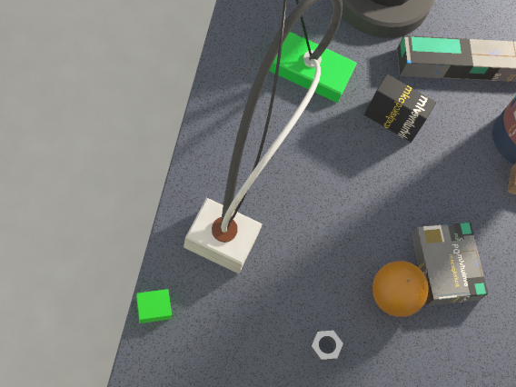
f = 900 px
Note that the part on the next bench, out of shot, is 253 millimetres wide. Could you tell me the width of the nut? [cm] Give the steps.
Depth ≈ 102.0 cm
Edge pixels: (313, 341), (339, 351)
Size in the image = √((339 − 313)² + (351 − 341)²) = 28 px
Real size = depth × size in the image ÷ focal length = 102.0 × 28 ÷ 900 = 3.2 cm
